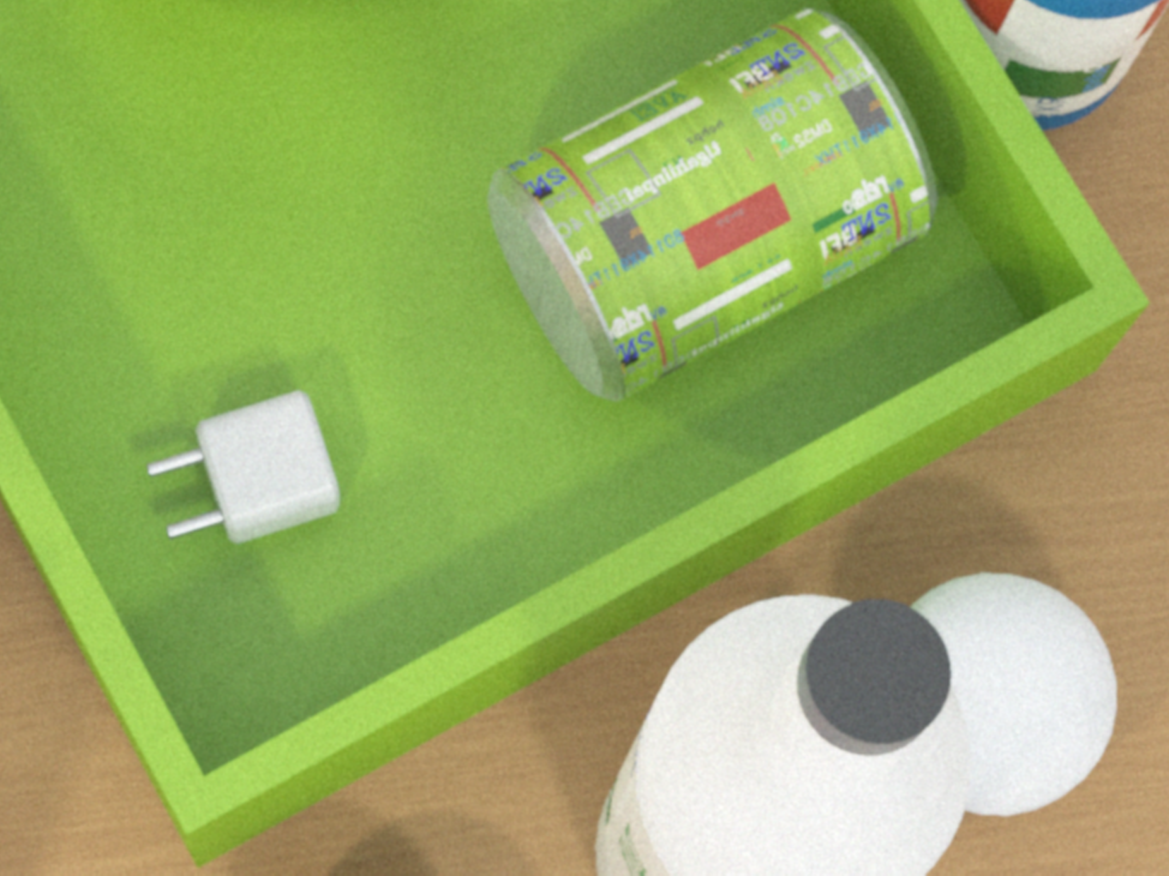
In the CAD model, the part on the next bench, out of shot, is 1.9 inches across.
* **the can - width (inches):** 2.9
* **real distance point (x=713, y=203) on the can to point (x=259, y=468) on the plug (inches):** 5.9
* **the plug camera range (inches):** 40.5
